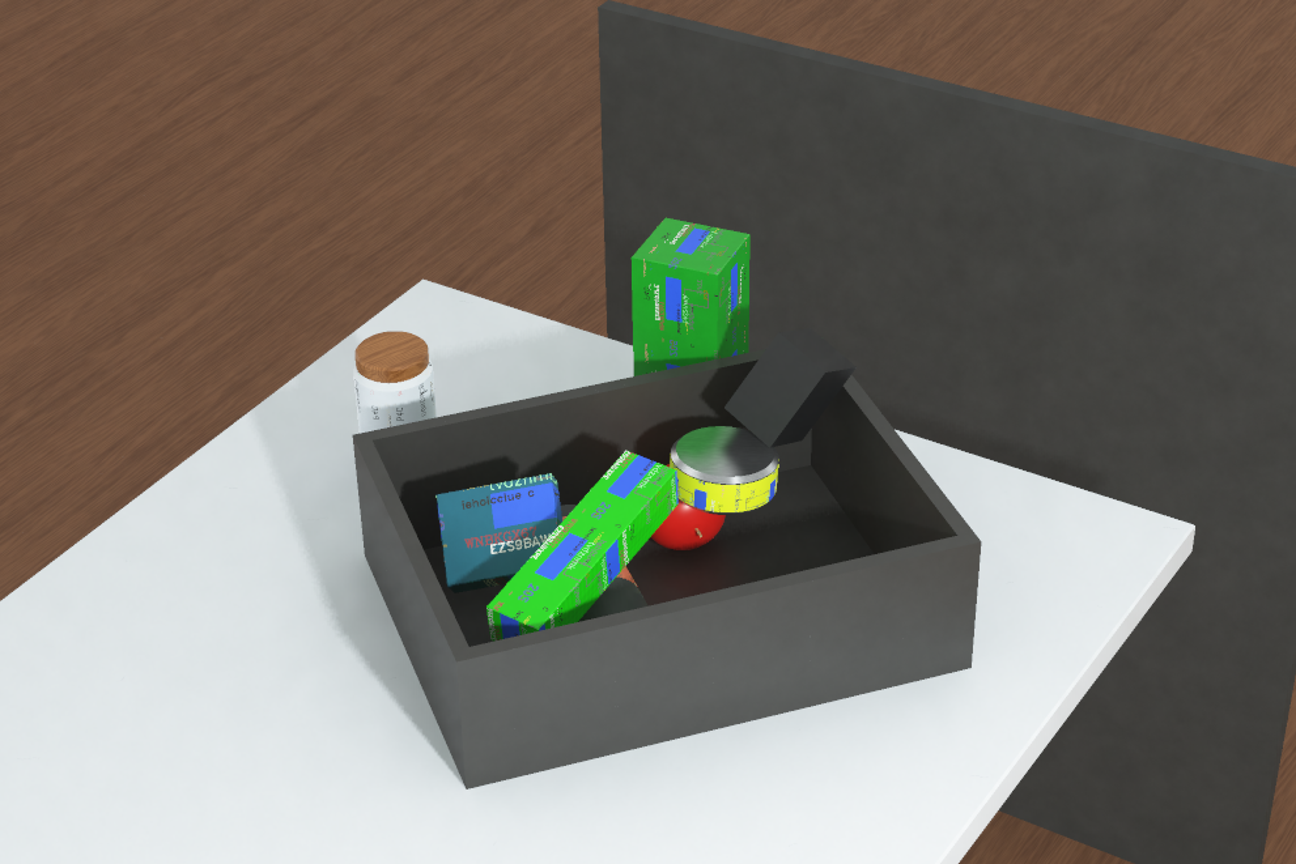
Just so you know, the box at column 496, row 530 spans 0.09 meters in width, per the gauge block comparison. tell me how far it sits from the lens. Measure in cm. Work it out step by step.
Physical span = 9.0 cm, as given
Endpoints: (442, 544), (562, 522)
Span in pixels = sqrt((562 - 442)**2 + (544 - 522)**2) = 122 px
Focal length ~ 2520 px
Distance from the camera = focal length * physical span / span in pixels = 2520 * 9.0 / 122 = 185.9 cm
